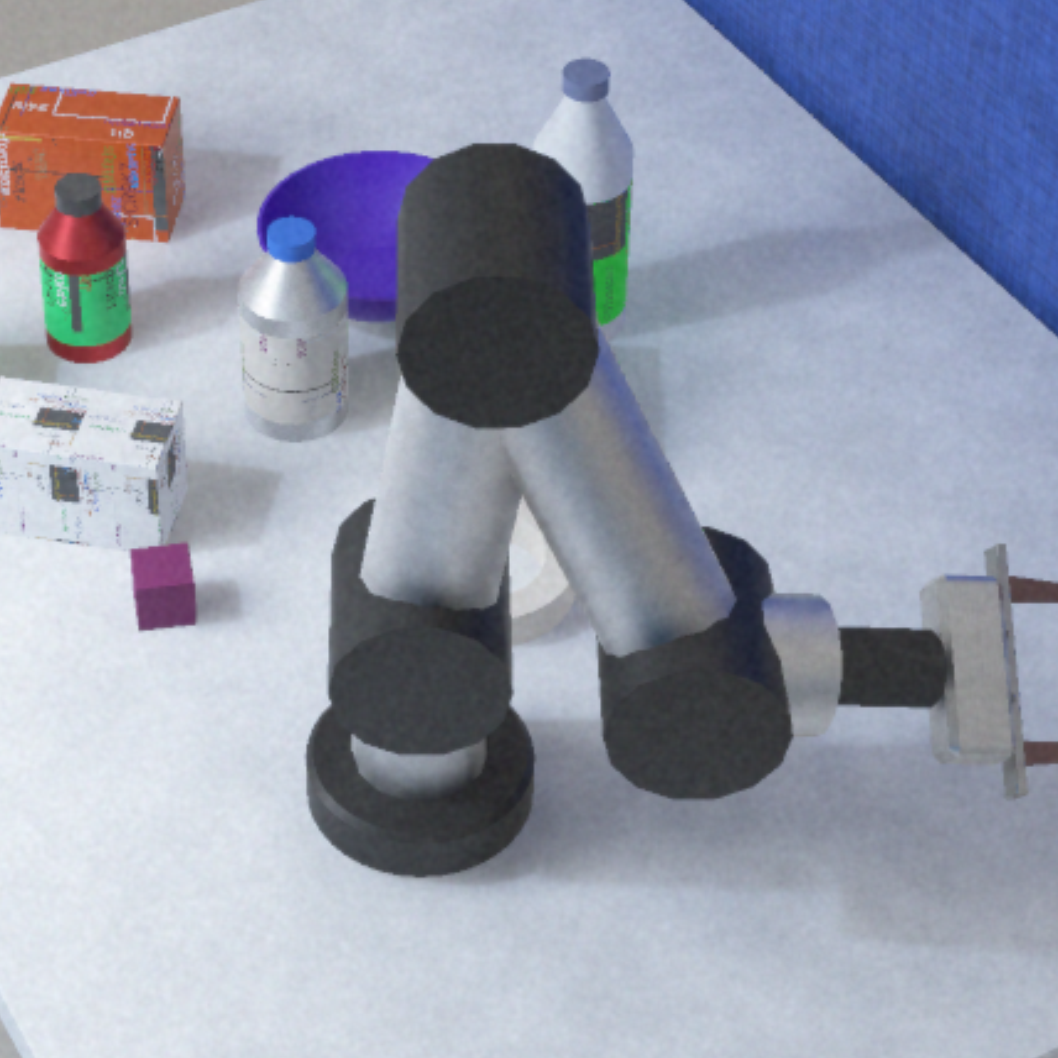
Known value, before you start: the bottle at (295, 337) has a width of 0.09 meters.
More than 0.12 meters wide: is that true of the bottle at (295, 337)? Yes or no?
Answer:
No
